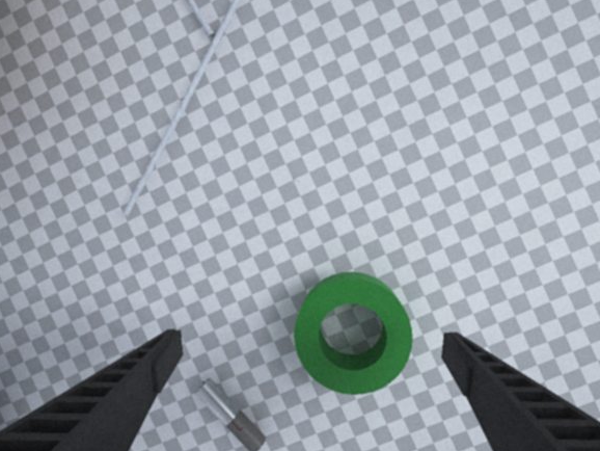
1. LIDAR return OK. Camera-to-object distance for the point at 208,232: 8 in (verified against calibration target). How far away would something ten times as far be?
It works out to 80 in.
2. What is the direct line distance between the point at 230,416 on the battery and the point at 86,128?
7 in
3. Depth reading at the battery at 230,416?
That's 8 in.
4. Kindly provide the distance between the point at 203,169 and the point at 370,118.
It comes to 4 in.
